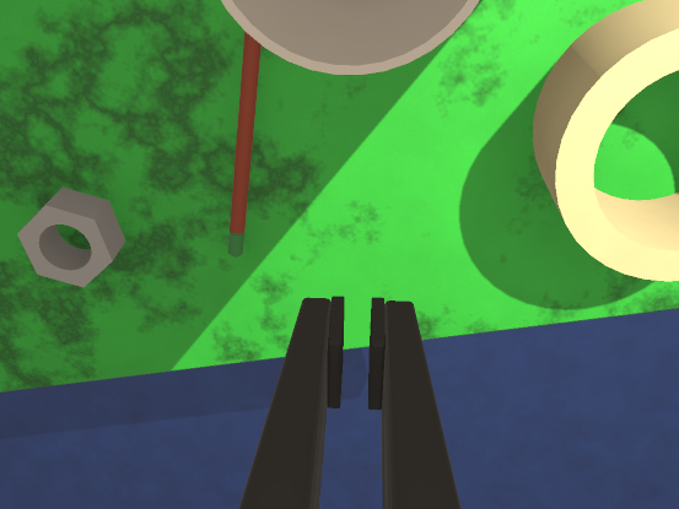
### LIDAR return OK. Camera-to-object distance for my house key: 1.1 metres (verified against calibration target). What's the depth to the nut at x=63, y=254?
about 0.35 metres

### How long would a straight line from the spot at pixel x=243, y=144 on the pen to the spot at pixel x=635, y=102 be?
about 0.17 metres

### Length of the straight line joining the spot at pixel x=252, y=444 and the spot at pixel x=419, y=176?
about 1.26 metres

